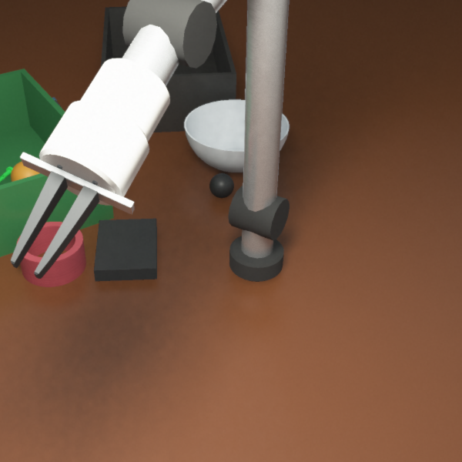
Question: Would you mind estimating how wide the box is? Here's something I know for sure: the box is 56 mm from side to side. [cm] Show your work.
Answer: Actual size = 5.6 cm (from the question)
No estimate is needed, so the answer is 5.6 cm.
